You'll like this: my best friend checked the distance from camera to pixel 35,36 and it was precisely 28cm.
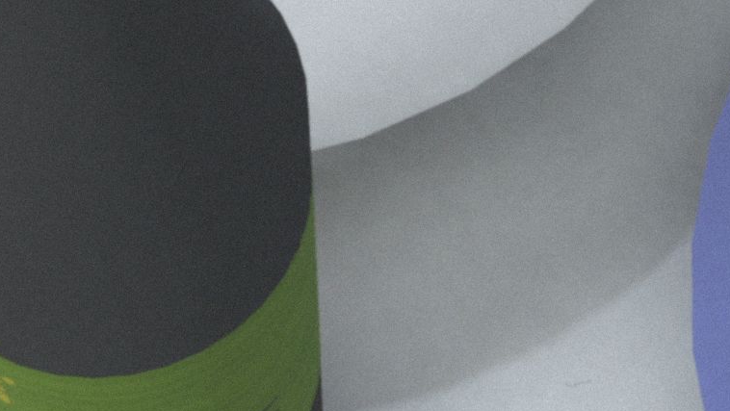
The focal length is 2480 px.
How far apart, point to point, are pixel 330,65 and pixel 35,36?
19.5cm
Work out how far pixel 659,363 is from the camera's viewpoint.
46.7cm
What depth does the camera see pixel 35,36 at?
28cm
